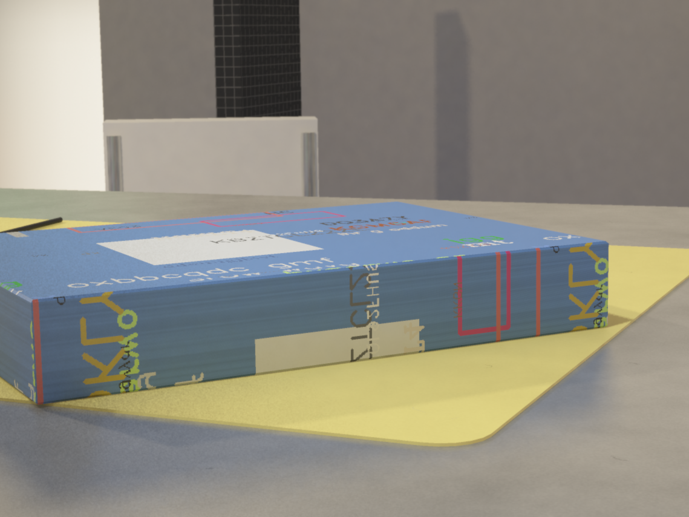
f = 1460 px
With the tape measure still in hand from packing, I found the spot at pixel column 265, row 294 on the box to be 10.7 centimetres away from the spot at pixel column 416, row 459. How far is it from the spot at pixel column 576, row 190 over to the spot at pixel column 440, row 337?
About 421.8 centimetres.
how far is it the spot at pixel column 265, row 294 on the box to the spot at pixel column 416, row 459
10.7 centimetres.
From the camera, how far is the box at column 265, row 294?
About 46.7 centimetres.
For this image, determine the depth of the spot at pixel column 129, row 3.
About 610.4 centimetres.
